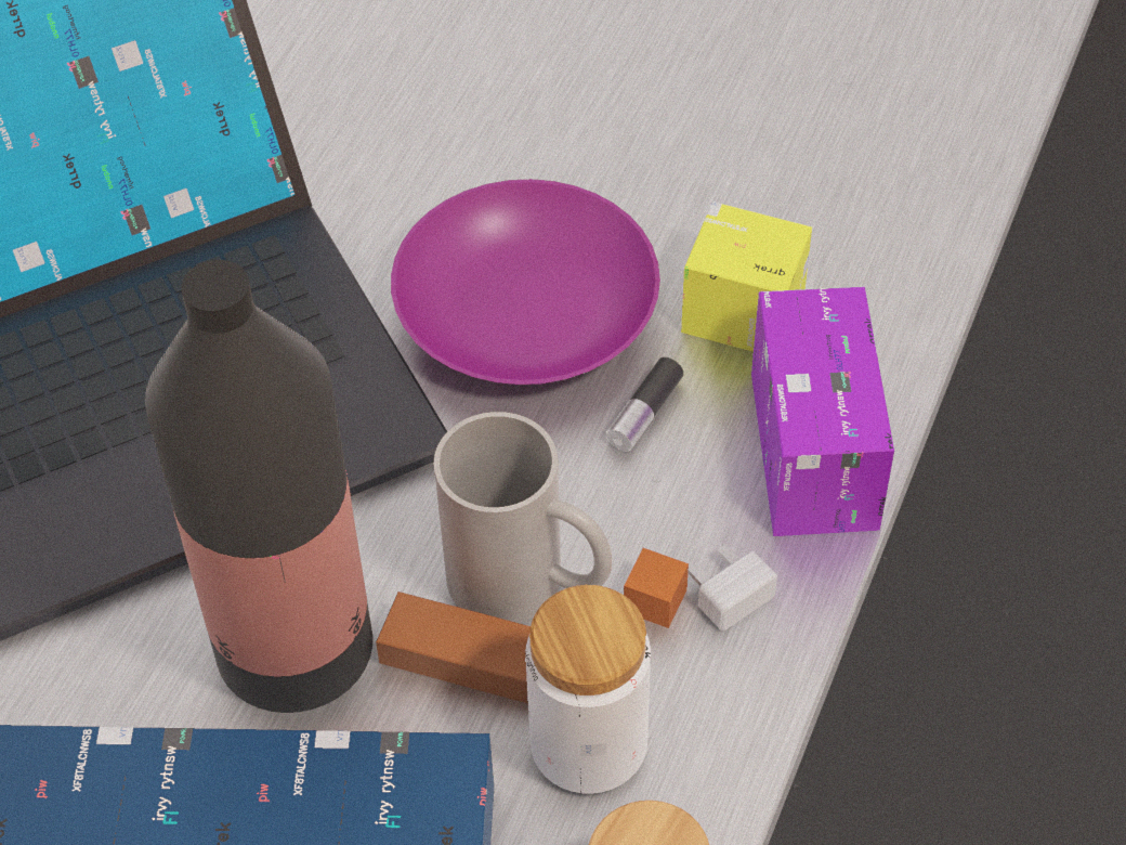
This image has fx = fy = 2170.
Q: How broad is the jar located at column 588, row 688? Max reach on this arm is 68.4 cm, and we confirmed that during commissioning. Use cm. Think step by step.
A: Distance from the camera ~ 110.4 cm
Endpoints: (527, 689), (649, 689)
Size in pixels = 649 - 527 = 122 px
True size = distance from the camera * size in pixels / focal length = 110.4 * 122 / 2170 = 6.2 cm
